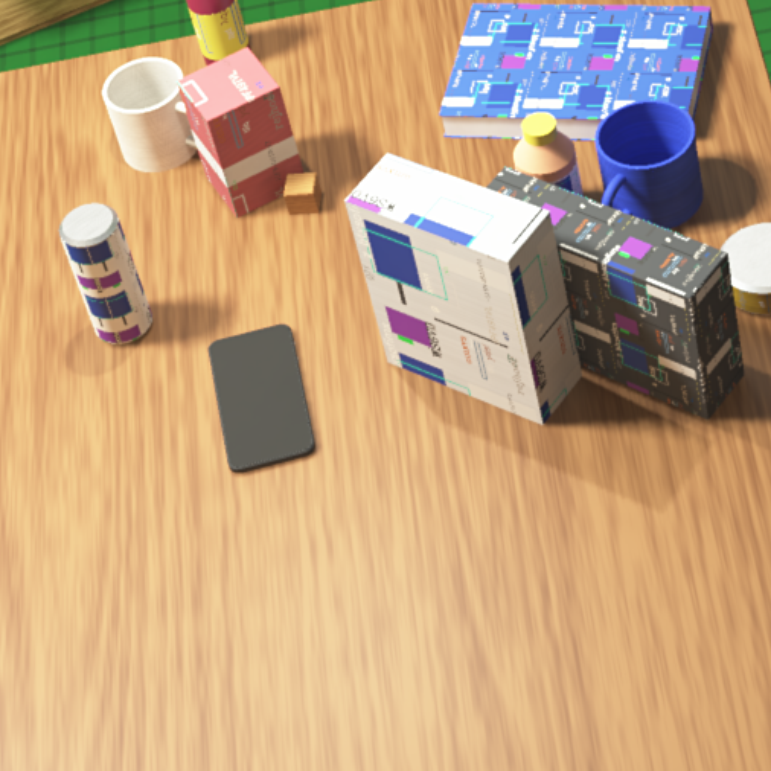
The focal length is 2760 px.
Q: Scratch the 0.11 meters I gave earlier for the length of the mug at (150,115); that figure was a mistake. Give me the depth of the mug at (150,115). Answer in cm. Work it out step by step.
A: True size ~ 11.1 cm
Edges: (137, 60), (160, 172)
Size in the image = sqrt((160 - 137)**2 + (172 - 60)**2) = 114 px
Distance from the camera = focal length * true size / size in the image = 2760 * 11.1 / 114 = 268.7 cm
